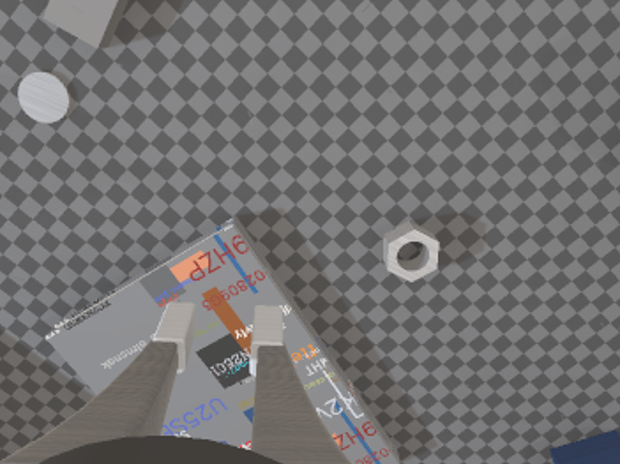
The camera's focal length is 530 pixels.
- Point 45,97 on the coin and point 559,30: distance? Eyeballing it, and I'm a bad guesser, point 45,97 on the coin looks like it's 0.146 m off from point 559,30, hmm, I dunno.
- about 0.246 m
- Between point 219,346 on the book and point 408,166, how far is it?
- about 0.14 m
